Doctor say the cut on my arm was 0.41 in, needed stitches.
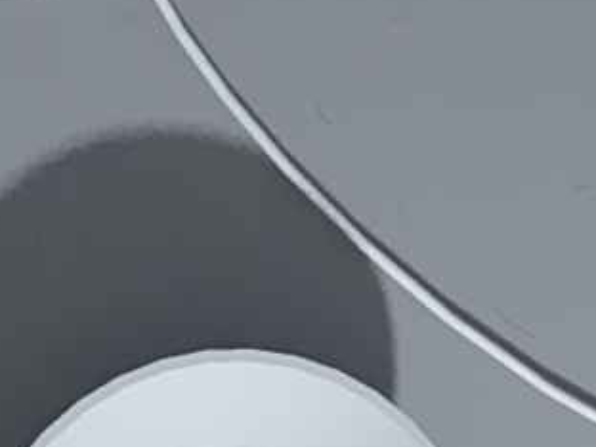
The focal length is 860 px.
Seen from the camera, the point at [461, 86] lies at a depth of 10.4 in.
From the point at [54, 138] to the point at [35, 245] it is 1.2 in.
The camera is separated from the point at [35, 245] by 9.3 in.
